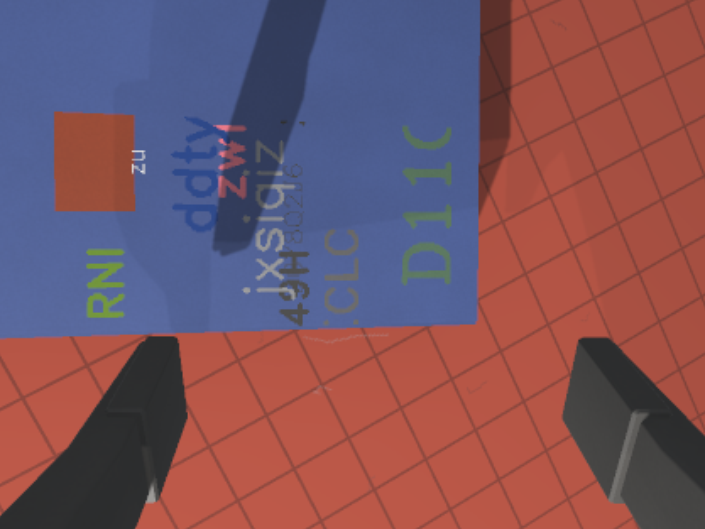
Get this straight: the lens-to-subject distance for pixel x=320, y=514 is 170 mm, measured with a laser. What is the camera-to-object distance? 170 mm
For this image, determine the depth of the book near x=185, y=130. about 131 mm
